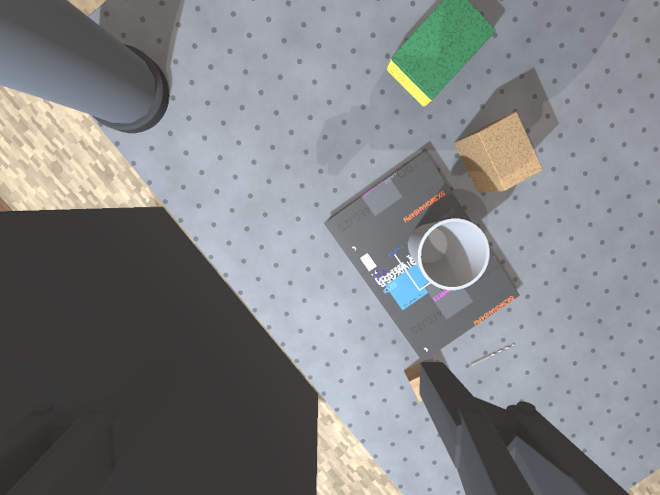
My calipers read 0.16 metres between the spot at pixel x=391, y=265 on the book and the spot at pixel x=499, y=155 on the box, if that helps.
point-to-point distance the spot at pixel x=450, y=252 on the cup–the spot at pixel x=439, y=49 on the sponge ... 0.214 metres
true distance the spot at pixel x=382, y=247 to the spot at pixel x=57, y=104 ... 1.348 metres
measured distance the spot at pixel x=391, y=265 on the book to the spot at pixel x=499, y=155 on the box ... 0.16 metres
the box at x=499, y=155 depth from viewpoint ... 0.358 metres
